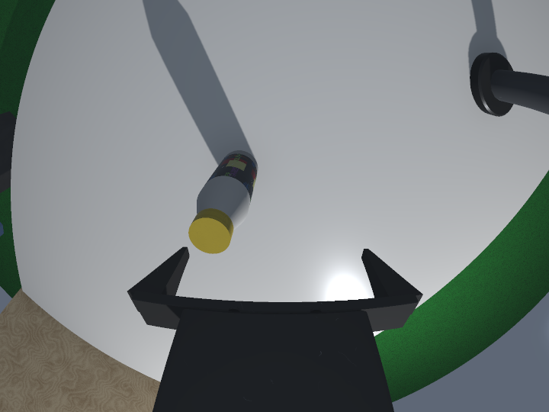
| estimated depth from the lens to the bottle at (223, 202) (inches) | 7 |
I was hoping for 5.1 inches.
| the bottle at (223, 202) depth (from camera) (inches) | 7 |
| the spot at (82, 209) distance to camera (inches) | 12.7 |
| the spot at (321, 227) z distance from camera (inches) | 12.8 |
